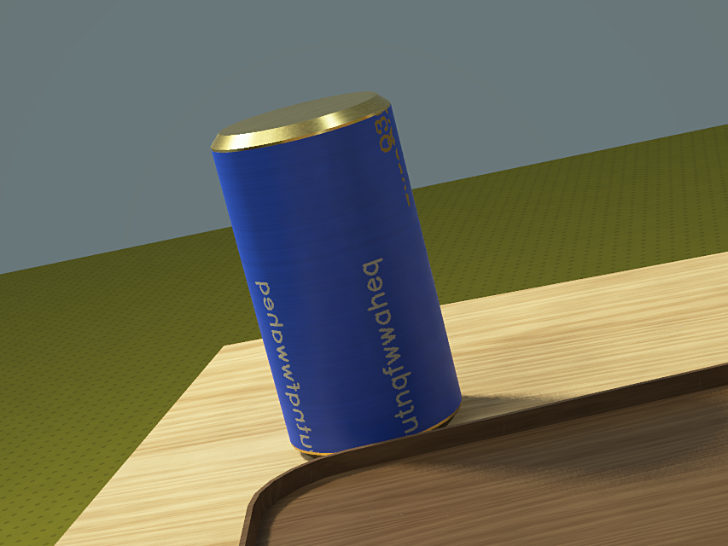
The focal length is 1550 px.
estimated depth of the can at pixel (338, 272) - 53 centimetres
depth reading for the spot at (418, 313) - 55 centimetres
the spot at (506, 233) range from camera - 421 centimetres
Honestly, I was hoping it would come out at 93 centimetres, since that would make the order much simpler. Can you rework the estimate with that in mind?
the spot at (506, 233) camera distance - 421 centimetres
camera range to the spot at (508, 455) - 51 centimetres
